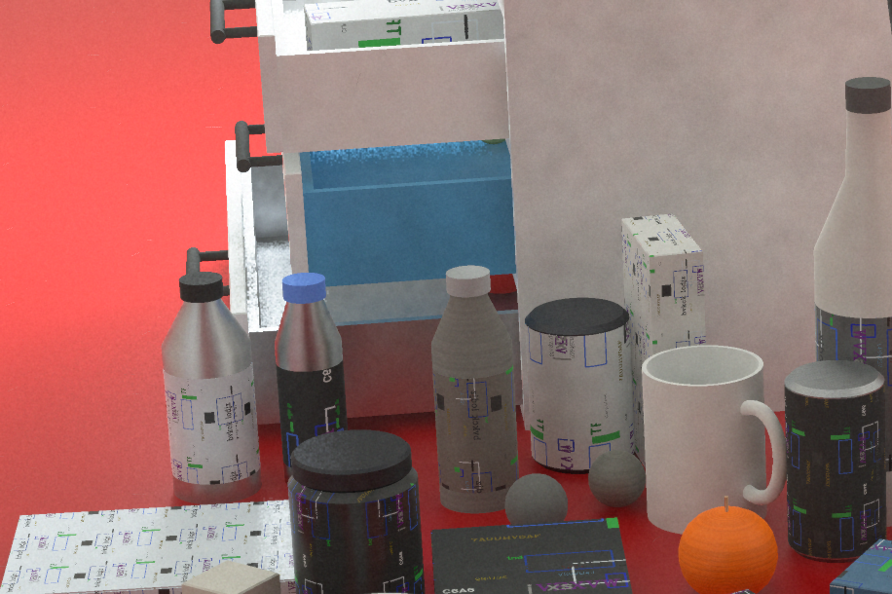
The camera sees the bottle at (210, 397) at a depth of 2.4 m.
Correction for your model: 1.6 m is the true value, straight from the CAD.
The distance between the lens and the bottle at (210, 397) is 1.6 m.
